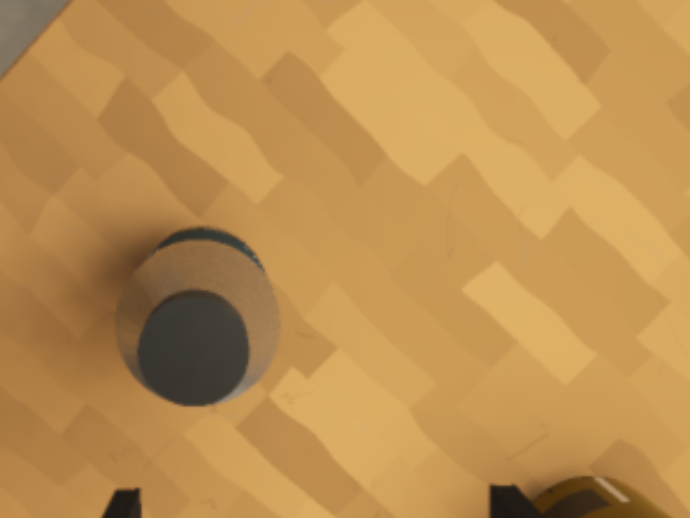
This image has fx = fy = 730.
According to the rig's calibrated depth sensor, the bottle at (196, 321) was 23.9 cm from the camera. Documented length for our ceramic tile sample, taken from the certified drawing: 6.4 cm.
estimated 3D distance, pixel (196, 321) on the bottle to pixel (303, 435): 17.5 cm
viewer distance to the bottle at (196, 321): 23.9 cm
